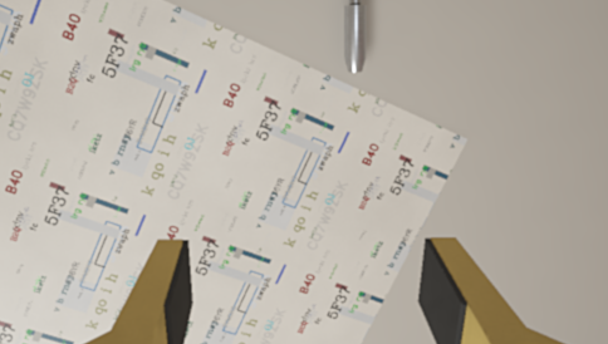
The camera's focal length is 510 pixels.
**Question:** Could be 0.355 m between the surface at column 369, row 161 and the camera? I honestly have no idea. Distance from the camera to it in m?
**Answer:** about 0.296 m

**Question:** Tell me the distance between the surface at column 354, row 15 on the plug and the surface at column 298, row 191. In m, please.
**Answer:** about 0.101 m

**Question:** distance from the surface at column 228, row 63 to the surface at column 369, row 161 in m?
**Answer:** about 0.098 m

